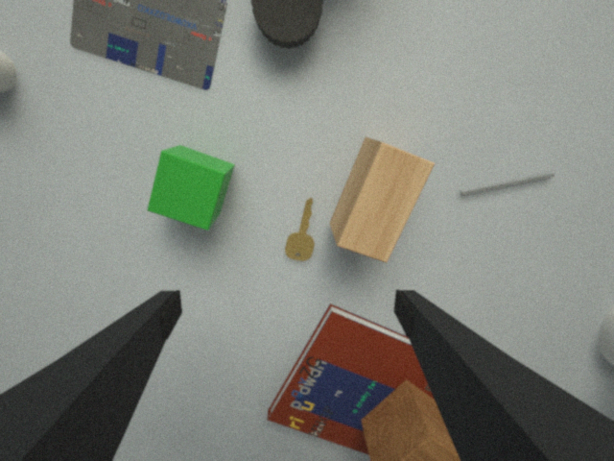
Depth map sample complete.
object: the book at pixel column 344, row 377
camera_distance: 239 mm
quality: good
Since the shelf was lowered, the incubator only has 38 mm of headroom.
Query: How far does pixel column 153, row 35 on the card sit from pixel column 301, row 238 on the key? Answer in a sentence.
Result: The vector from pixel column 301, row 238 on the key to pixel column 153, row 35 on the card has a length of 133 mm.
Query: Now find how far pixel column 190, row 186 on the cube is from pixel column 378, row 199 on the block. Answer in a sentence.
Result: Taking depth into account, pixel column 378, row 199 on the block and pixel column 190, row 186 on the cube are 92 mm apart.
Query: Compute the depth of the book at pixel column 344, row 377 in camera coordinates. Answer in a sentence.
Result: The range from the camera to the book at pixel column 344, row 377 is 239 mm.
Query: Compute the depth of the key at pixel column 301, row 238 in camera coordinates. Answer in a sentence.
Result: The key at pixel column 301, row 238 has a depth from the camera of 213 mm.
